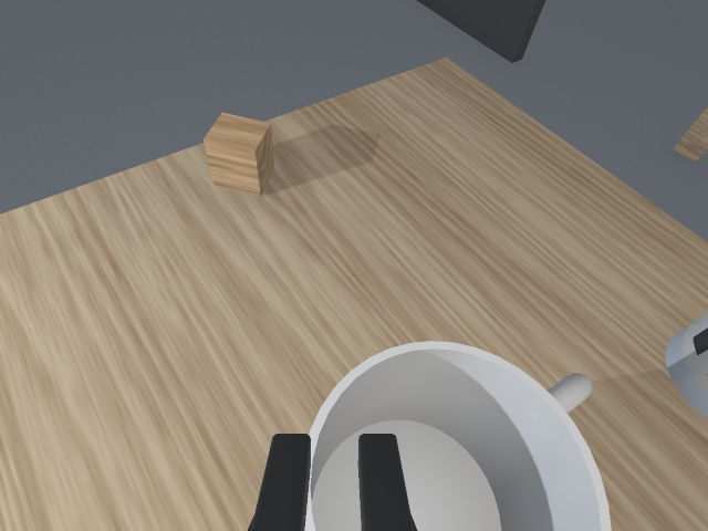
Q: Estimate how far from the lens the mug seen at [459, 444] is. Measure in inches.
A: The depth is 8.5 in.
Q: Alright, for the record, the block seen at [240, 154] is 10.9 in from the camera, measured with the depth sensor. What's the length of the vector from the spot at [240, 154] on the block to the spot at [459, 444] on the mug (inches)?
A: 8.1 in
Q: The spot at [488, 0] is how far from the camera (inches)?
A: That's 64.4 in.
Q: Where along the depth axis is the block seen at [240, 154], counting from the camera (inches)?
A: That's 10.9 in.
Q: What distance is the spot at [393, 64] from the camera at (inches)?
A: 63.1 in.
